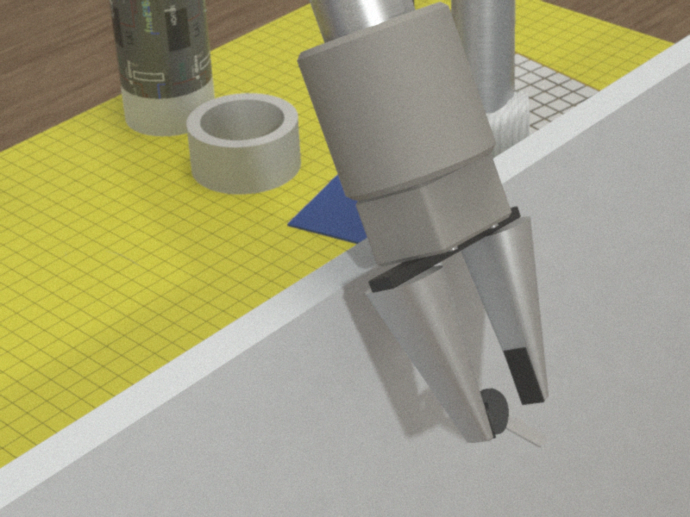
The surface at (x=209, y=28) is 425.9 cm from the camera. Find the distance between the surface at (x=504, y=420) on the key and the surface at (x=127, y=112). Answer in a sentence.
It comes to 100.6 cm.
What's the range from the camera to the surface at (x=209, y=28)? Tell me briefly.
425.9 cm, as you mentioned.
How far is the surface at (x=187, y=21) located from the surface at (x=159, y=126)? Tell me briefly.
13.1 cm
